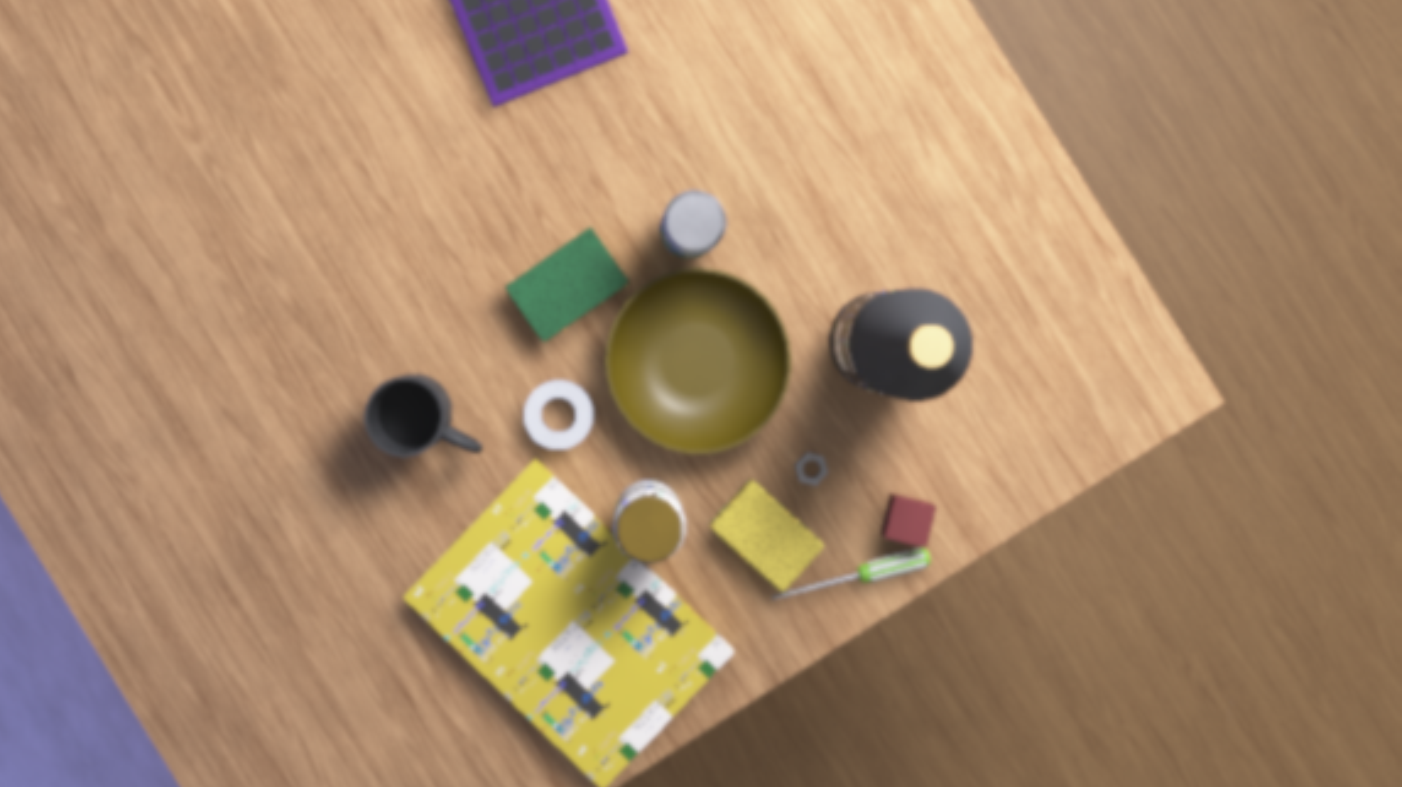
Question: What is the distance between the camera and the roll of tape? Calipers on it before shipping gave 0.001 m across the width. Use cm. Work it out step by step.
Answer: 0.001 m can't be right, so I'll go by the picture.
Actual size ~ 5.8 cm
Edge pixels: (525, 414), (591, 414)
Size in the image = 591 - 525 = 66 px
Focal length ~ 1980 px
Depth = focal length * actual size / size in the image = 1980 * 5.8 / 66 = 174.0 cm
